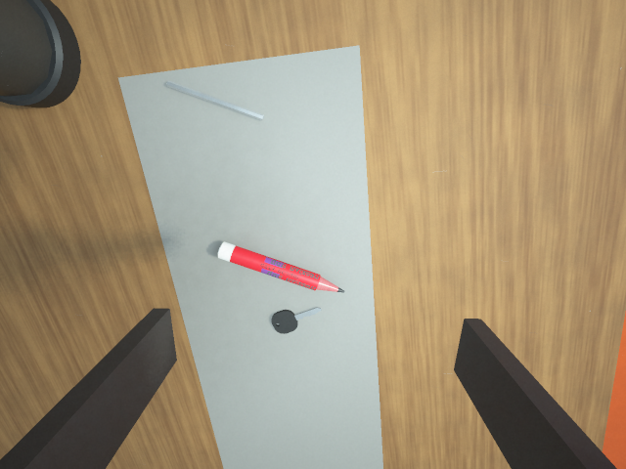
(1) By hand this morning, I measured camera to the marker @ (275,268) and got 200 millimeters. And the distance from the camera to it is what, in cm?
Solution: 20 cm
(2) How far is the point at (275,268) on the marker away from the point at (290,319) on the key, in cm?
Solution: around 4.7 cm
